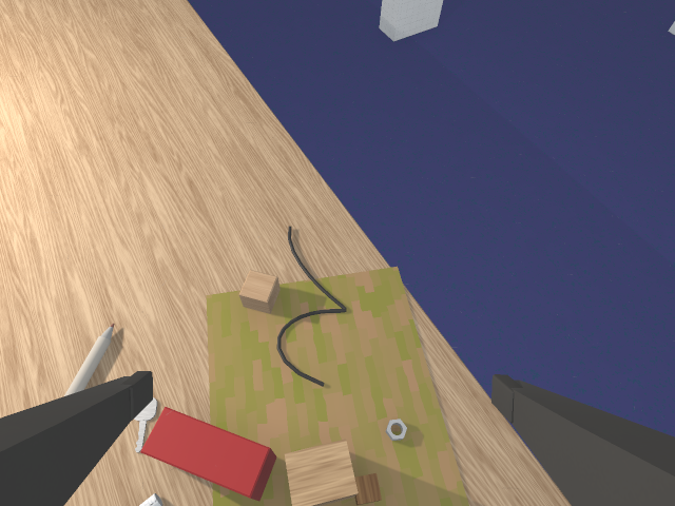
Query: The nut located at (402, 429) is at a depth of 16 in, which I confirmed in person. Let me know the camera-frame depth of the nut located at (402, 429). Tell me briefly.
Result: From what you told me, 16 in.
